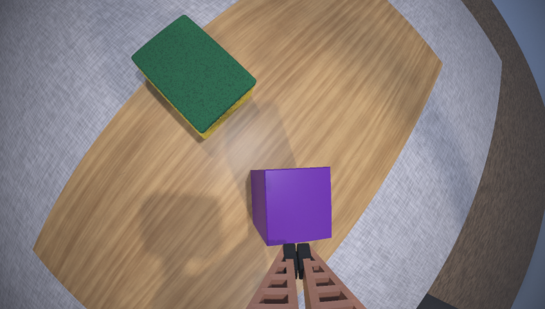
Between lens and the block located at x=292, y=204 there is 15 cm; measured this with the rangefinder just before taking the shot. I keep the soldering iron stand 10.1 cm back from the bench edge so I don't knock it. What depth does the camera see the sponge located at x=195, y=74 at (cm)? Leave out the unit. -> 17.6
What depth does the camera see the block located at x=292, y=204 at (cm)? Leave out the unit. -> 15
